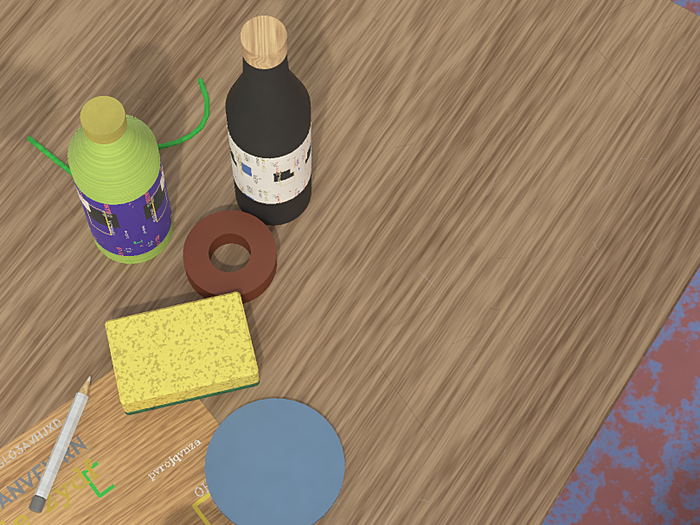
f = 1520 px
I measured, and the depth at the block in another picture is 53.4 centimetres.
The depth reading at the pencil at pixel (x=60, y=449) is 109.2 centimetres.
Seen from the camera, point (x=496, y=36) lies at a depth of 124.6 centimetres.
